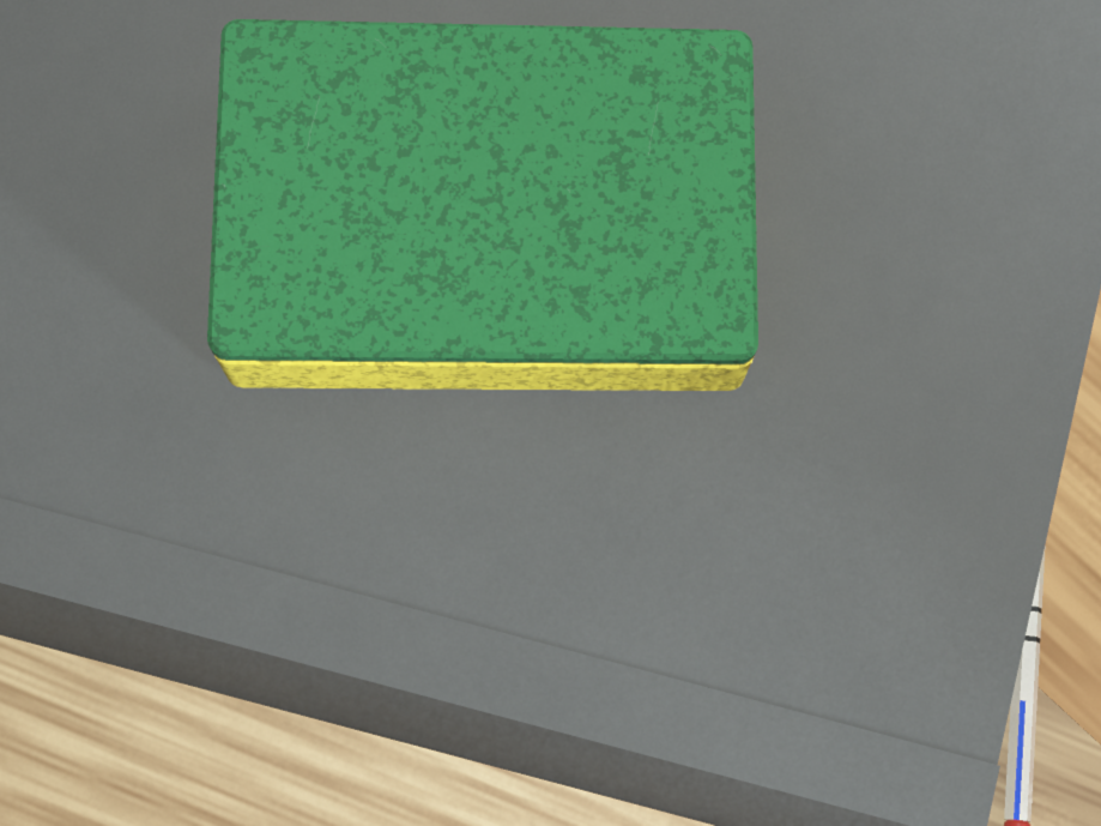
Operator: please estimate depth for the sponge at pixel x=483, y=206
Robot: 42.4 centimetres
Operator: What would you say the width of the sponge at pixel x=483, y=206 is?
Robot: 7.4 centimetres
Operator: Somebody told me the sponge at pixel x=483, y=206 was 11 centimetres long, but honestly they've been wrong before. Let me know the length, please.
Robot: 10.7 centimetres
